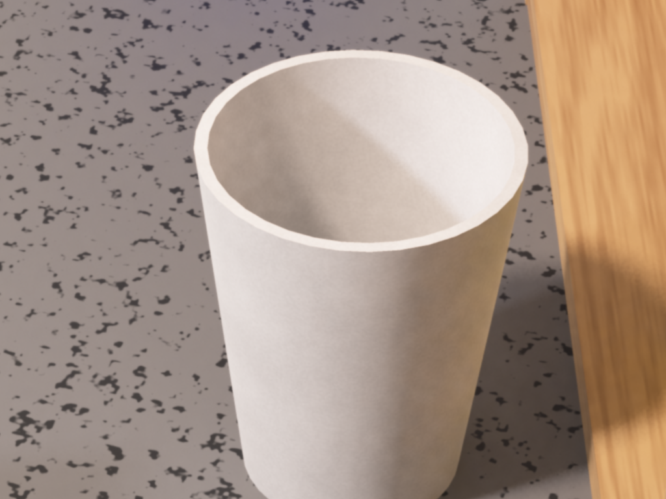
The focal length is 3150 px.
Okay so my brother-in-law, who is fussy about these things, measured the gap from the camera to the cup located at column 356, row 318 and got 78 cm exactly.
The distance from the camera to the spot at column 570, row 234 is 92 cm.
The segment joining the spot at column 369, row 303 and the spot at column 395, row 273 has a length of 1 cm.
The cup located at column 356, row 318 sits 78 cm from the camera.
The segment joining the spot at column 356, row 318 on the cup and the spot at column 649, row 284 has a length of 15 cm.
